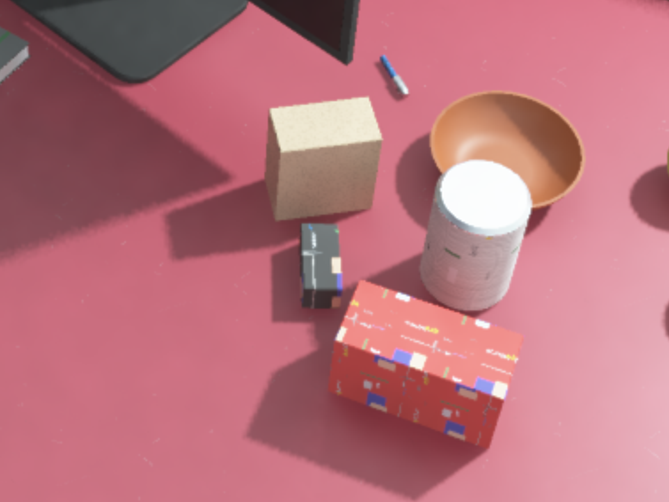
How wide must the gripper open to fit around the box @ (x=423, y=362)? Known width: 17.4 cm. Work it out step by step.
Real size = 17.4 cm (from the question)
There's nothing to calculate: the width is 17.4 cm.
